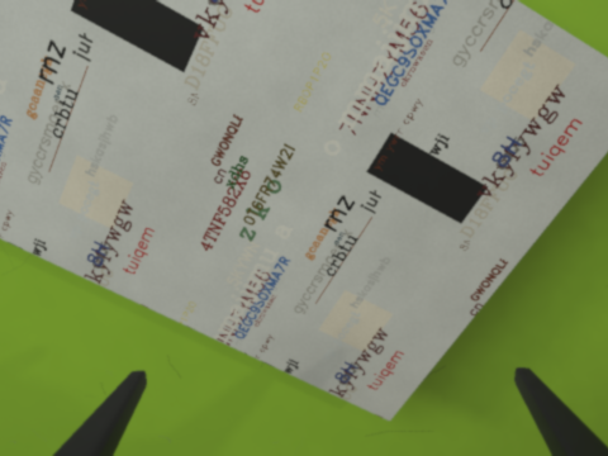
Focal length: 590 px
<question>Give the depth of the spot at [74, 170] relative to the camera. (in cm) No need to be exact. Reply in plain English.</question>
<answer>Estimated at 20 cm.</answer>
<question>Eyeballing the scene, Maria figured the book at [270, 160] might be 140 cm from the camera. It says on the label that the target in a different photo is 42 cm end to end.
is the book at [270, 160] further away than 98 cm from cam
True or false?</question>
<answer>false</answer>
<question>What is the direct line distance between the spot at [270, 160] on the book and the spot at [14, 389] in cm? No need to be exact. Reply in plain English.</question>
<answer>19 cm</answer>
